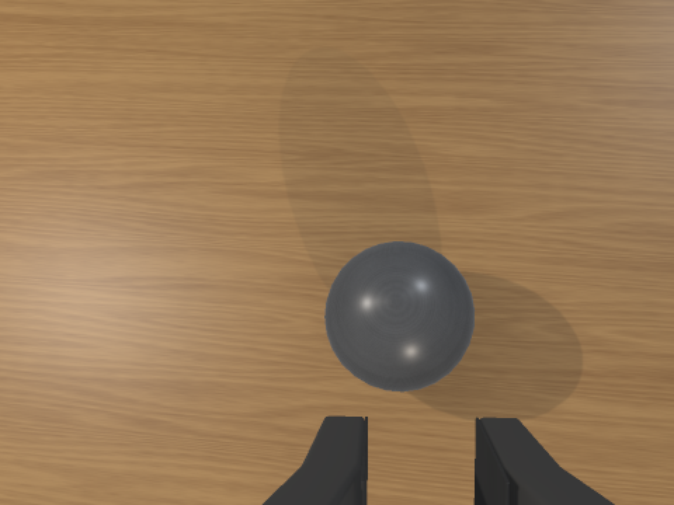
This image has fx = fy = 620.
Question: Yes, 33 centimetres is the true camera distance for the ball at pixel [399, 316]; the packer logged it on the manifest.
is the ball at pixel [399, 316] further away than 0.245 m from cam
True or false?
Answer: true

